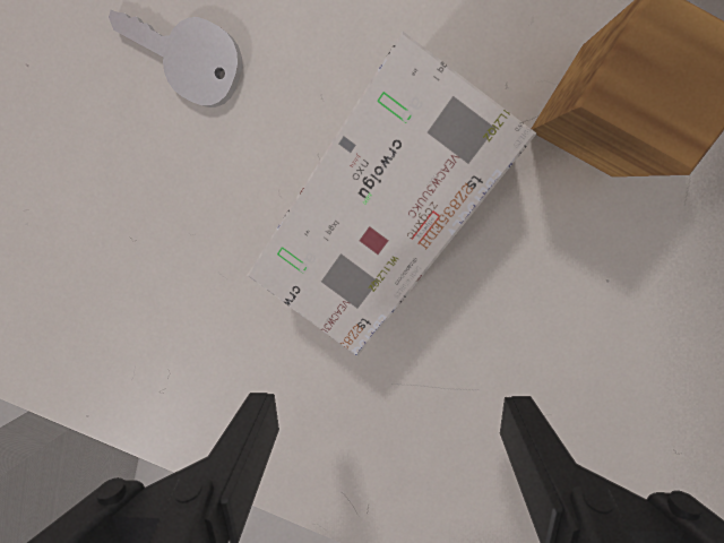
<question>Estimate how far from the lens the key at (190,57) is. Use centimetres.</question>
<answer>13.4 cm</answer>
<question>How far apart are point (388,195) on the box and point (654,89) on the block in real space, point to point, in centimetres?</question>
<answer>6.6 cm</answer>
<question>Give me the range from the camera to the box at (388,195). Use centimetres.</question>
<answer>10.7 cm</answer>
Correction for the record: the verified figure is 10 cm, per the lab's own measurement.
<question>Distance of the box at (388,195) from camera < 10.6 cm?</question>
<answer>yes</answer>
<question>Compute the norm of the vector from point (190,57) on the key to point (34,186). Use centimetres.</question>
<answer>8.5 cm</answer>
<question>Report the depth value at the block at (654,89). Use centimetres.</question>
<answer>7.7 cm</answer>
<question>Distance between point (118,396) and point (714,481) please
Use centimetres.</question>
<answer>24.1 cm</answer>
